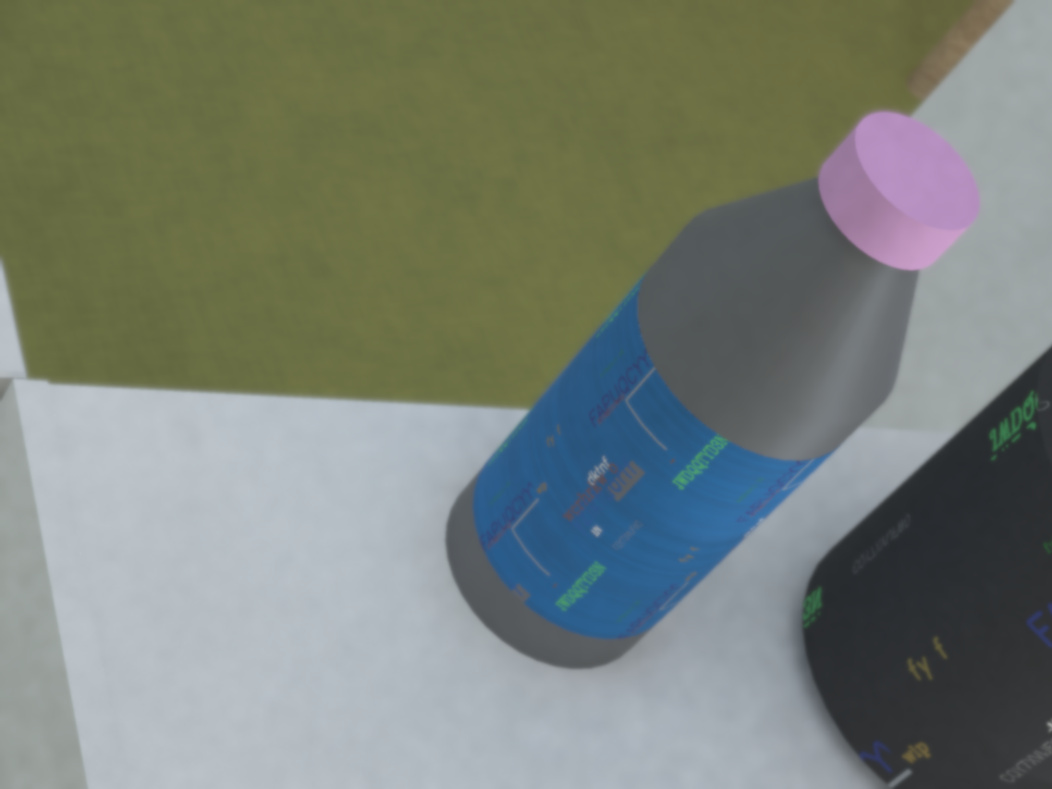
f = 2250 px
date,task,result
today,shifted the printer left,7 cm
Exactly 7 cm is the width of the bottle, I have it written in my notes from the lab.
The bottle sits 59 cm from the camera.
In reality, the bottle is 7 cm wide.
